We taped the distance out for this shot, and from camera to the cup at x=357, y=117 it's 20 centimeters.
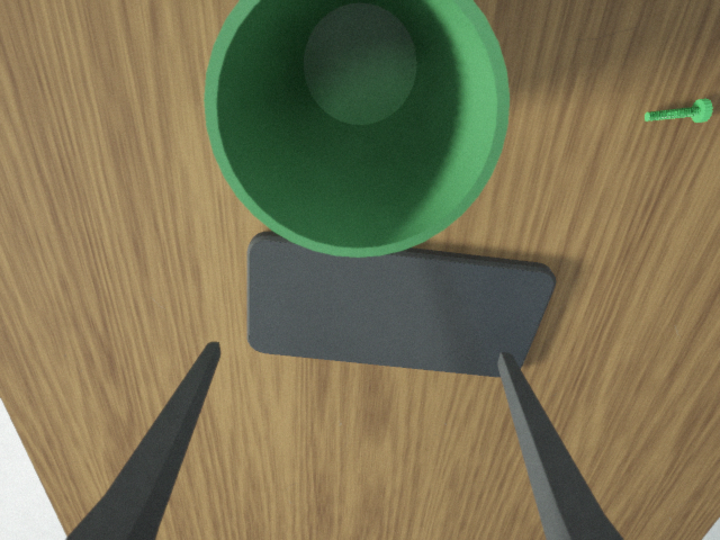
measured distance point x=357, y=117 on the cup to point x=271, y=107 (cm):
6
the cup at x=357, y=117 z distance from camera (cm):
20
